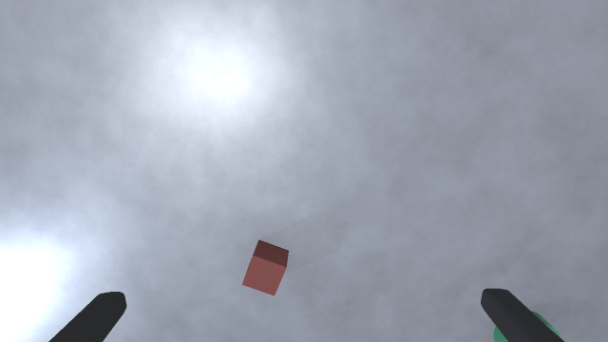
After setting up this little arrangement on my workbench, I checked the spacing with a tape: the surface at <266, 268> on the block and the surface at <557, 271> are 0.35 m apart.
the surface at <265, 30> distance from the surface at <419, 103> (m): 0.179
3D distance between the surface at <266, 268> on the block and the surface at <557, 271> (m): 0.35
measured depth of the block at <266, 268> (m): 0.352
